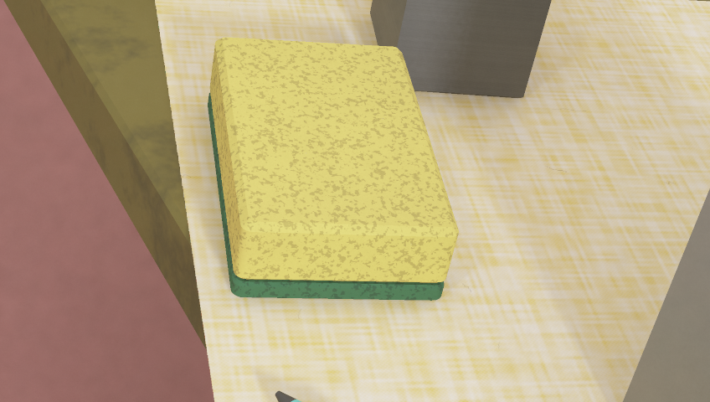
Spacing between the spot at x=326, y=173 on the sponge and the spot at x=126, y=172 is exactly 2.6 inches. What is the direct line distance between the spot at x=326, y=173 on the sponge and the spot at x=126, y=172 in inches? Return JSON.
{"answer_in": 2.6}
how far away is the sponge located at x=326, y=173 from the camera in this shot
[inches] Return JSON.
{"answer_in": 12.7}
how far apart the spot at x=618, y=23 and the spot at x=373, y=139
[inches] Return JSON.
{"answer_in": 5.4}
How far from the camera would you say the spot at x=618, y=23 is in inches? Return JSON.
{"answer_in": 17.4}
